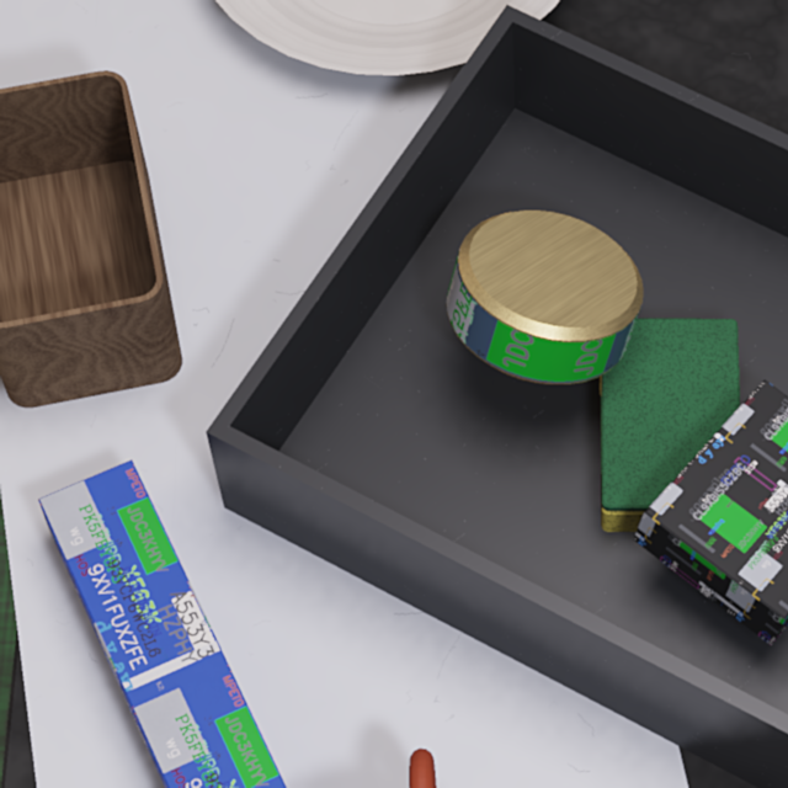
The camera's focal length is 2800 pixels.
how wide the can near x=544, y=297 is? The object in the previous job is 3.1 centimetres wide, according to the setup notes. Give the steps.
Distance from the camera ≈ 123.7 cm
Edge pixels: (455, 266), (633, 328)
Size in pixels = √((633 − 455)² + (328 − 266)²) = 188 px
Real size = distance from the camera × size in pixels / focal length = 123.7 × 188 / 2800 = 8.3 cm
